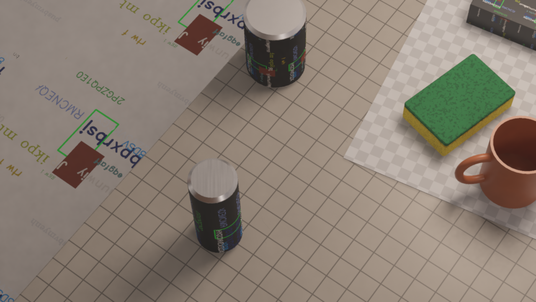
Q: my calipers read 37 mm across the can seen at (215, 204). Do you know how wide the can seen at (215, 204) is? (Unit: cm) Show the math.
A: Actual size: about 3.7 cm (your figure)
No estimate is needed, so the answer is 3.7 cm.
